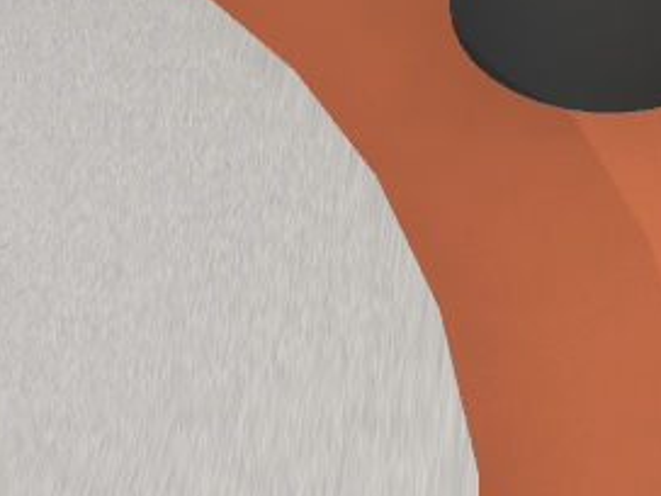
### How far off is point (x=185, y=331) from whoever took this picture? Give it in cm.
19.2 centimeters.

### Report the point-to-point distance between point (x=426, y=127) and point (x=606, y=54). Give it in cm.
2.7 centimeters.

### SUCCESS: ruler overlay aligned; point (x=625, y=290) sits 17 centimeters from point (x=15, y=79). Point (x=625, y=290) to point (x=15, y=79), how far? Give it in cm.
17 centimeters.

